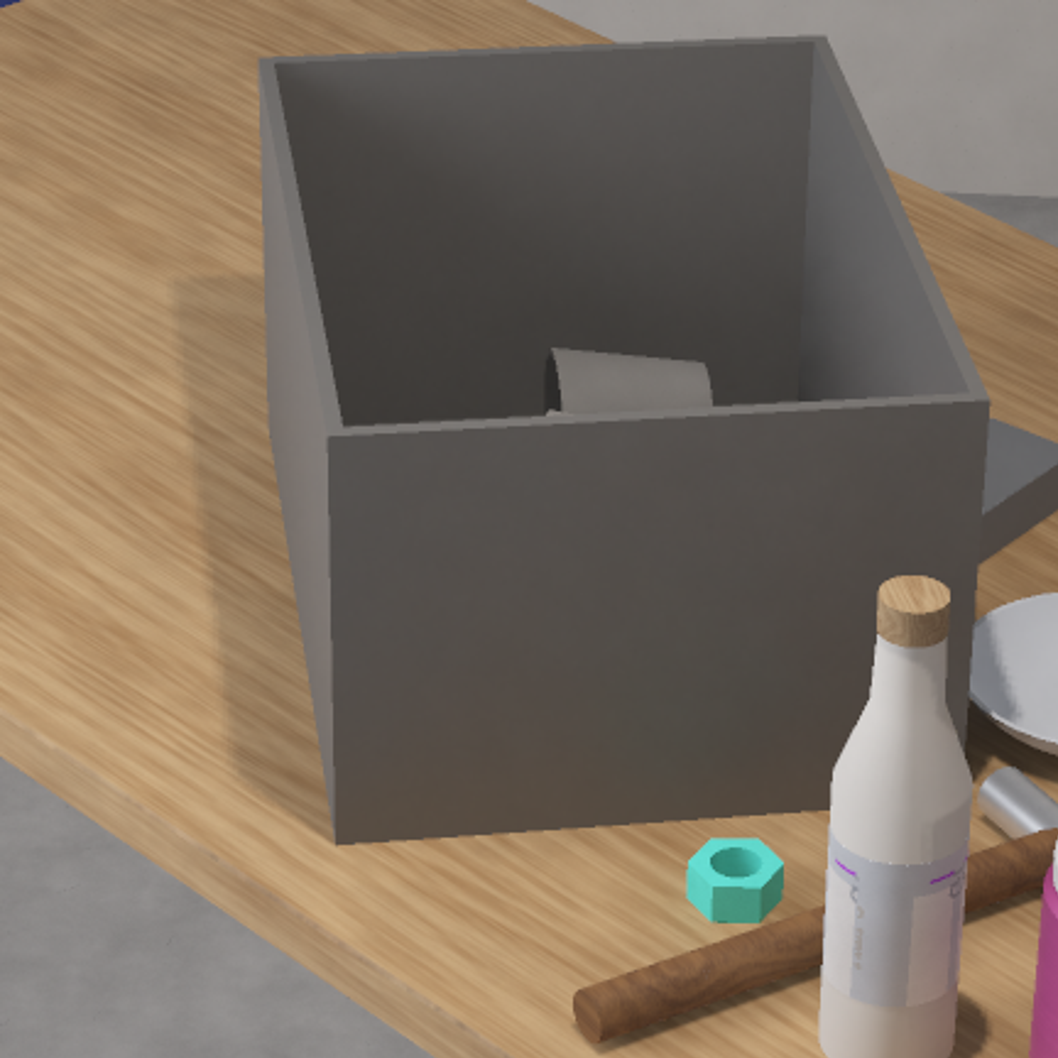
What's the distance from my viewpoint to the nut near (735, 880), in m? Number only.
1.96
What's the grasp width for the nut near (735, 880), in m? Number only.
0.04
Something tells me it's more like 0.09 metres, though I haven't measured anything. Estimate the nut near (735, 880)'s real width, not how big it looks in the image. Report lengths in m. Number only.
0.04
